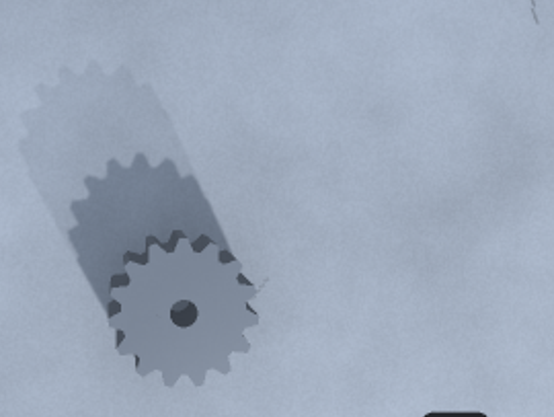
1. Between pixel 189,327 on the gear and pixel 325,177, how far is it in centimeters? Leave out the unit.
5
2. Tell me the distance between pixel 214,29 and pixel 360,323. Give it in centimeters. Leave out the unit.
8
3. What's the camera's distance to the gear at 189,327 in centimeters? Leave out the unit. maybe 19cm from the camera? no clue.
20
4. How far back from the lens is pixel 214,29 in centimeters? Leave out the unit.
22
